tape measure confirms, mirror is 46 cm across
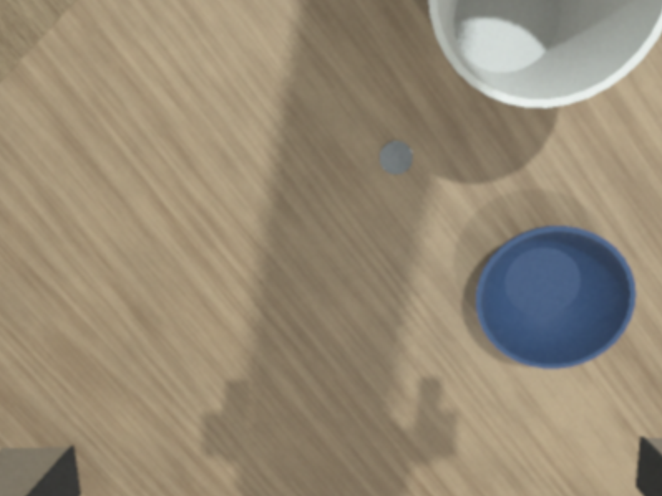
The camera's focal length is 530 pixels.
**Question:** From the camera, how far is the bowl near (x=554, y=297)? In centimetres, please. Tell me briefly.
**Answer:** It's roughly 33 cm from the lens.

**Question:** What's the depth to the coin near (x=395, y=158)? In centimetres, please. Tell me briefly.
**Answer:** Looks like 32.3 cm.

